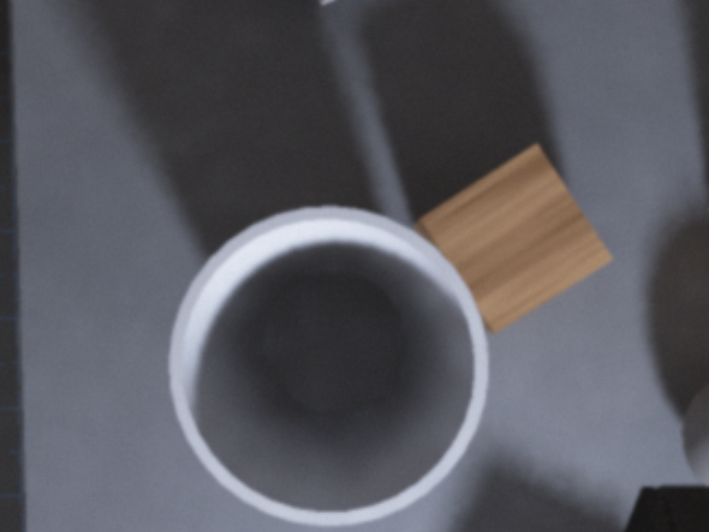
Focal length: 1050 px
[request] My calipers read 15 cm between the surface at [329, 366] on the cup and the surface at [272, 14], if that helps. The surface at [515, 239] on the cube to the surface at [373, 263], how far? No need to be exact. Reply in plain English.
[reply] I get 5 cm.
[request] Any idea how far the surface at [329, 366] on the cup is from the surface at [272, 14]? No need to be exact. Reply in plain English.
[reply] 15 cm, going by the figure you gave.
